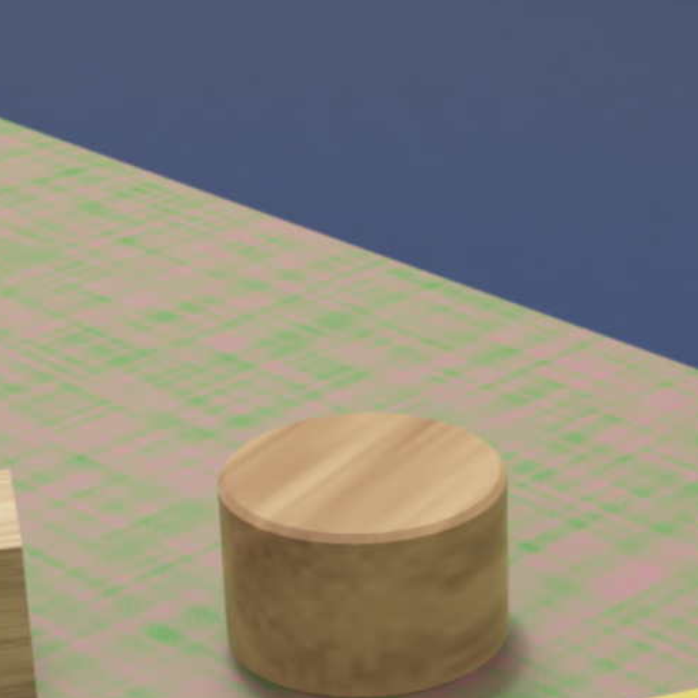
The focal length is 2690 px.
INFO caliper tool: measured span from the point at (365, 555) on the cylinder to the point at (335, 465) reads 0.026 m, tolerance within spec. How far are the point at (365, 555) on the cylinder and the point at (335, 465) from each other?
Using the given value, 0.026 m.
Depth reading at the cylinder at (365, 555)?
Depth: 0.412 m.
